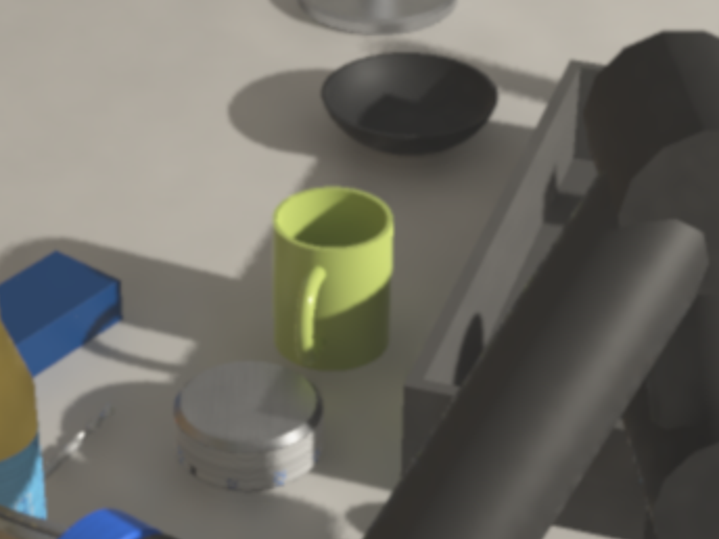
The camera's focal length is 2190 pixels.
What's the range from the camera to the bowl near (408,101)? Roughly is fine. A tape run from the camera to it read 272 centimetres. 272 centimetres
